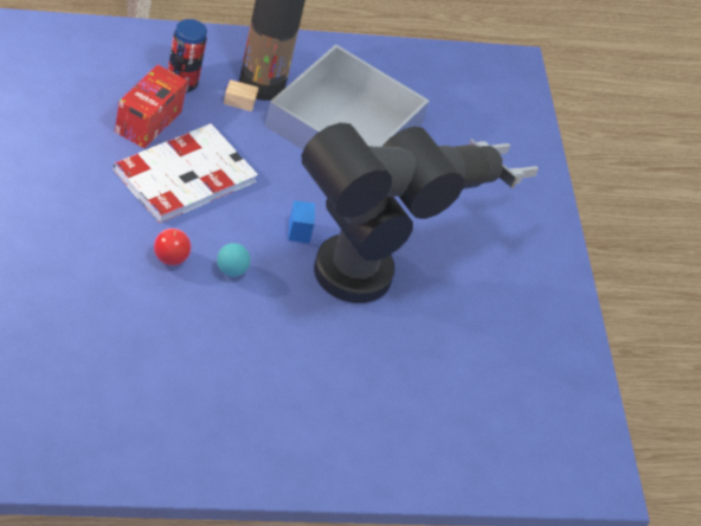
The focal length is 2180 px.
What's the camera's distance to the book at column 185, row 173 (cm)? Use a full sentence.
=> The distance between the lens and the book at column 185, row 173 is 383 centimeters.
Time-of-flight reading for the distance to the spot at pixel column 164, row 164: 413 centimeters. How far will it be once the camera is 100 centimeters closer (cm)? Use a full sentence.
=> That would be 313 centimeters.
